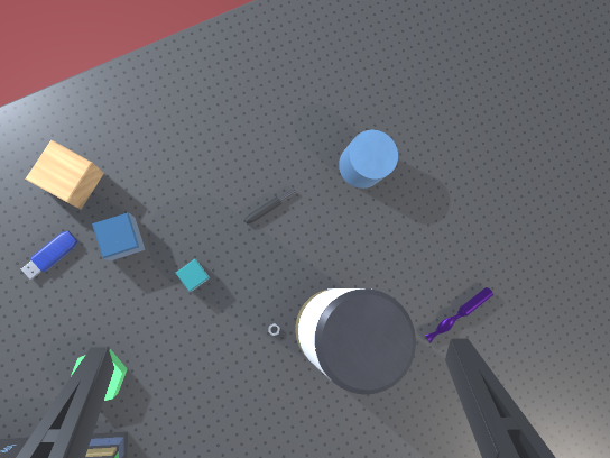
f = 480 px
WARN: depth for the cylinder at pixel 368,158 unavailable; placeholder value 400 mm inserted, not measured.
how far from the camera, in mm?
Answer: 429 mm
